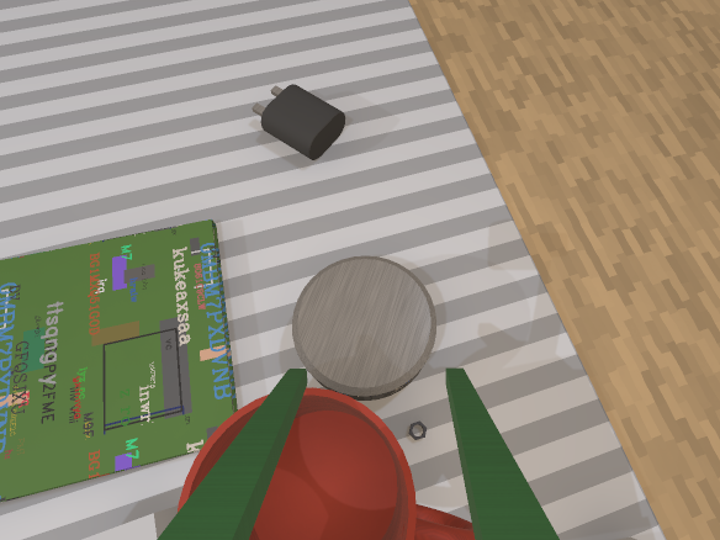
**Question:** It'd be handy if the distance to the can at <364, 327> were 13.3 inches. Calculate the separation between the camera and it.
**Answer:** 9.5 inches

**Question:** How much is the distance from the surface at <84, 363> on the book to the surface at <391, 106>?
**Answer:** 11.1 inches

